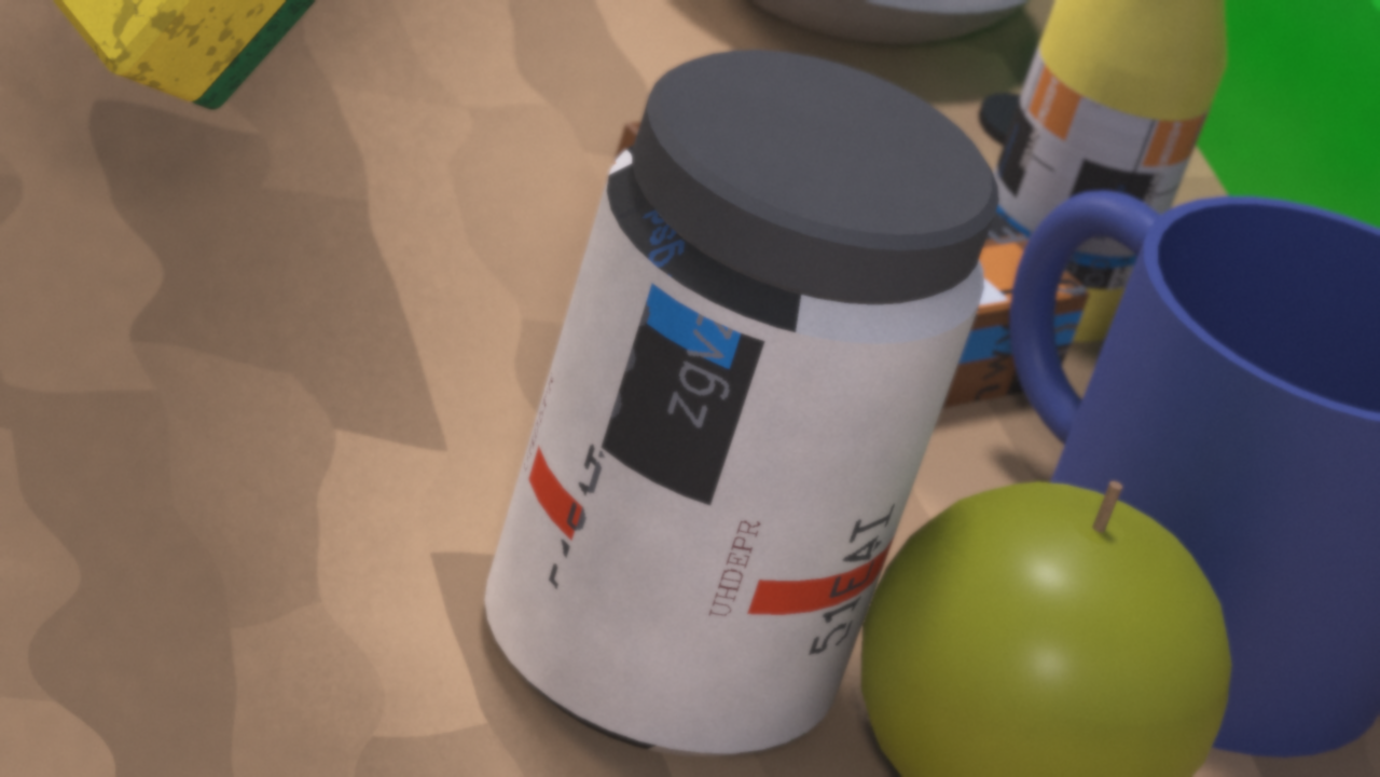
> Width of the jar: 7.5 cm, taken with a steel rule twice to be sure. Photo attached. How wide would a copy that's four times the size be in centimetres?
30 centimeters.
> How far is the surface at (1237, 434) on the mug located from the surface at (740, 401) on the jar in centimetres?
Around 12.6 centimeters.
